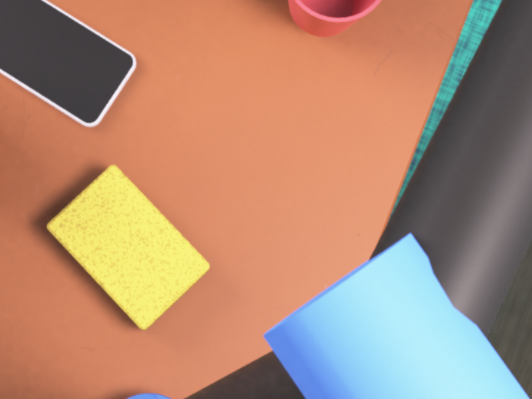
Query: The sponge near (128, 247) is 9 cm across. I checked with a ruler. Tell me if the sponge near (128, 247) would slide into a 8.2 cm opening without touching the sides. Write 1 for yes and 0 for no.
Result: 0
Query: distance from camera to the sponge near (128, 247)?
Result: 116 cm
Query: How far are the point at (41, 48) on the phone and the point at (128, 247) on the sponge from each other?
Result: 22.7 cm
